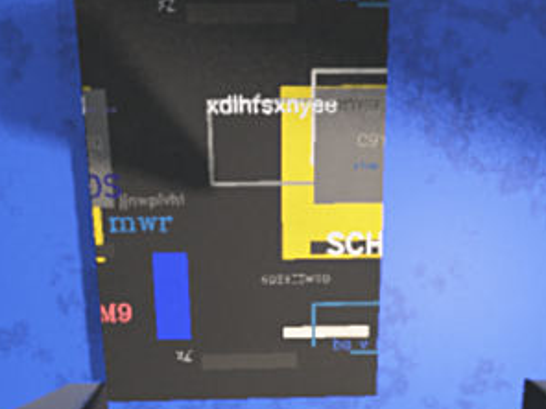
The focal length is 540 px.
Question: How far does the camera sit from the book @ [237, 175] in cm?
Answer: 27.4

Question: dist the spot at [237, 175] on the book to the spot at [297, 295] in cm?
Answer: 6.8

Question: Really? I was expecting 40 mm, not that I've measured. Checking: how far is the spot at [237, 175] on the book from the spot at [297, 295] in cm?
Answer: 6.8

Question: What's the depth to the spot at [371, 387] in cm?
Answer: 28.2

